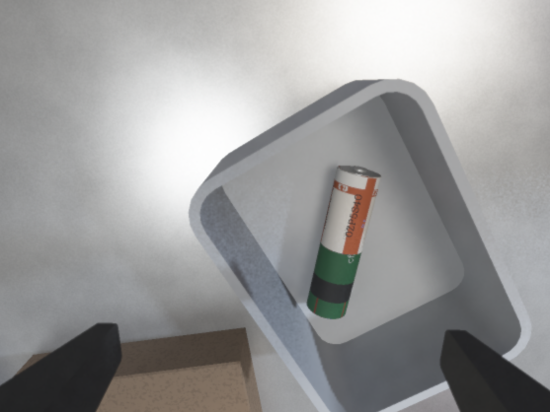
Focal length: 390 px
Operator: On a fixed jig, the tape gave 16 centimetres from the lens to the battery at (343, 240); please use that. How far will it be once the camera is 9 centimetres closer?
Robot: It works out to 7 centimetres.
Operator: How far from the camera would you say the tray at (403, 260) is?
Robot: Seen from the camera, the tray at (403, 260) lies at a depth of 18.2 centimetres.
